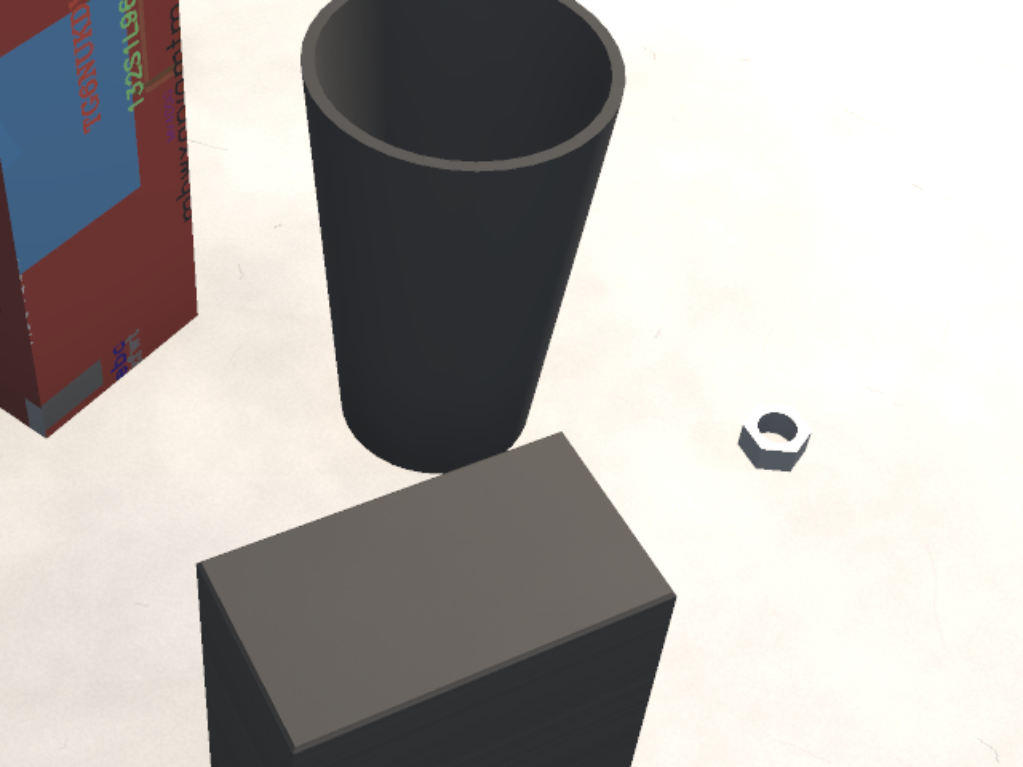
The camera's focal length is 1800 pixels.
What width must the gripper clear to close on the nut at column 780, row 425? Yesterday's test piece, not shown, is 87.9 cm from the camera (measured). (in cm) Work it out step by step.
Depth ≈ 47.4 cm
Endpoints: (742, 426), (804, 447)
Apparent size = √((804 - 742)² + (447 - 426)²) = 65 px
True size = depth · apparent size / focal length = 47.4 · 65 / 1800 = 1.7 cm
